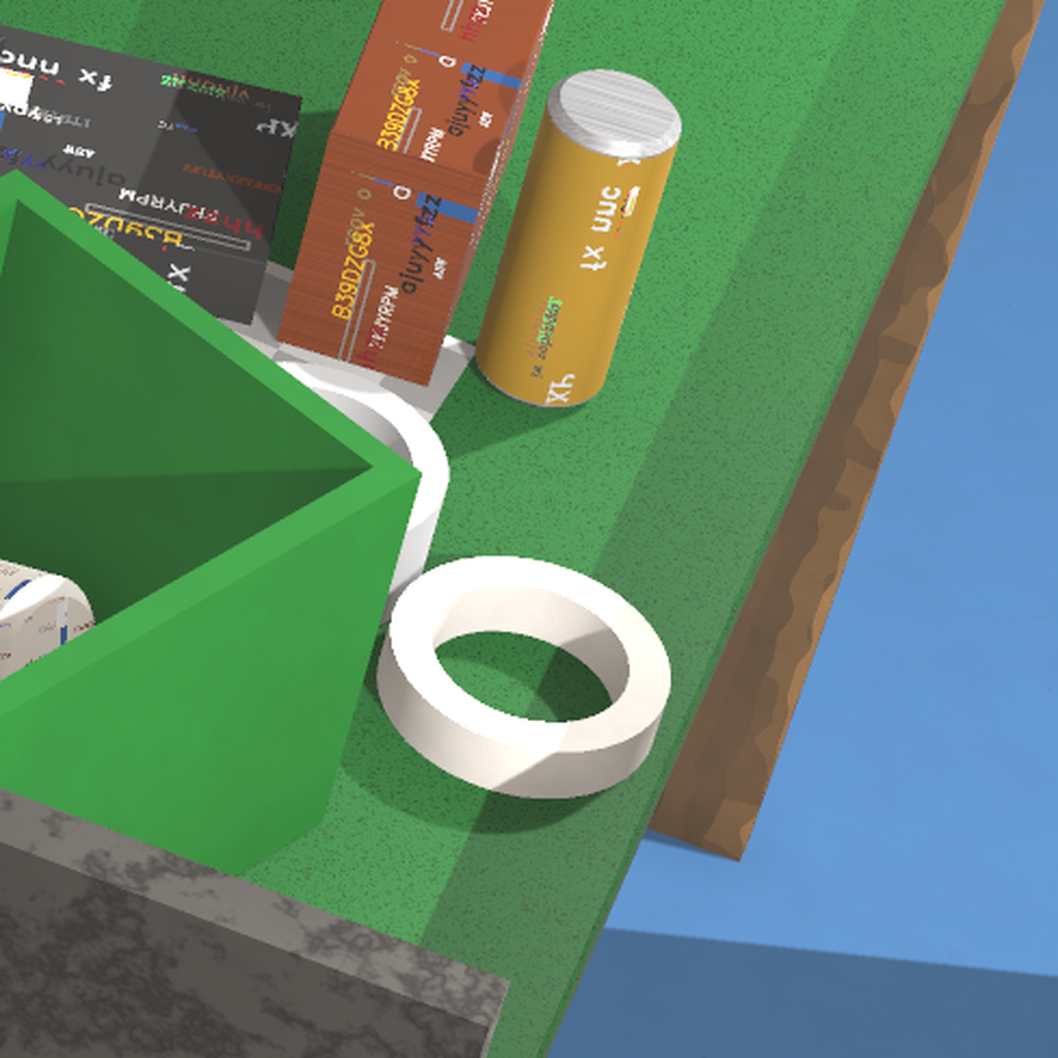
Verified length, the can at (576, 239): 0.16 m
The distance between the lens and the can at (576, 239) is 2.83 m.
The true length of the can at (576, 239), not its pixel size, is 0.16 m.
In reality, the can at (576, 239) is 0.06 m wide.
